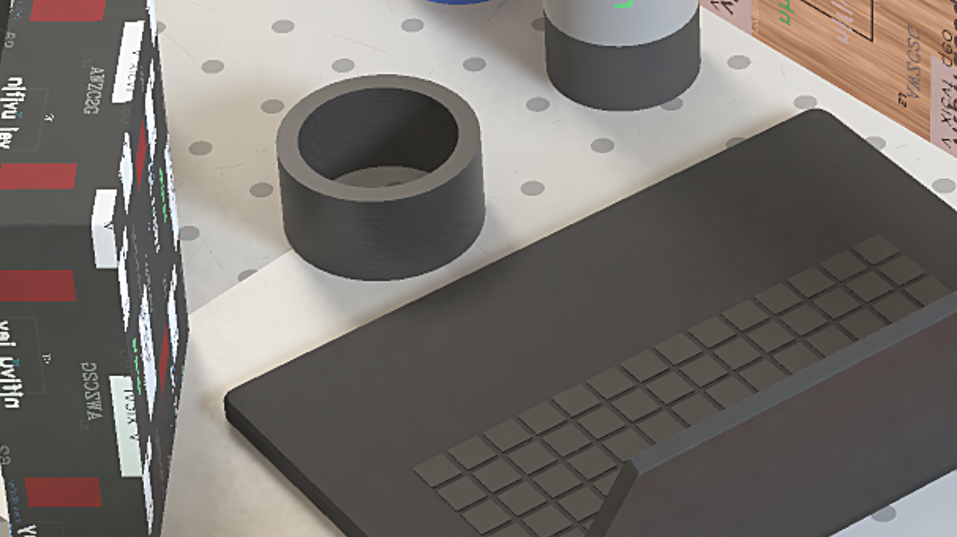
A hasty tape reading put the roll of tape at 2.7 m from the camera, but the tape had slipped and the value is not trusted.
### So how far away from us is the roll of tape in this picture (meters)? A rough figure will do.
2.3 m.

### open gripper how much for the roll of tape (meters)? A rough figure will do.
0.1 m.

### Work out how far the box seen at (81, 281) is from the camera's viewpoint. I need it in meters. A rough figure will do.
2.1 m.

